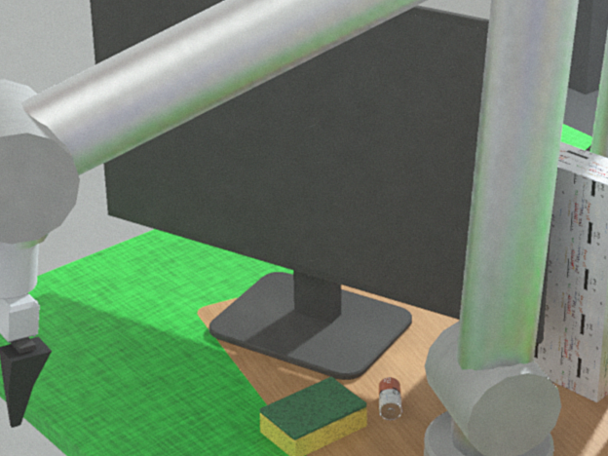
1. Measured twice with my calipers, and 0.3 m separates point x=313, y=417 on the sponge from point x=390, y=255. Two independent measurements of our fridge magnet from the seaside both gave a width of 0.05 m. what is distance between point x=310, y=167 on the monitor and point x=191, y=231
Around 0.3 m
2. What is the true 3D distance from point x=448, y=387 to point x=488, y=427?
Around 0.08 m
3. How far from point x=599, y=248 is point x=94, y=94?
Around 0.89 m
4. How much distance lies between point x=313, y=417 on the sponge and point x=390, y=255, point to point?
0.3 m
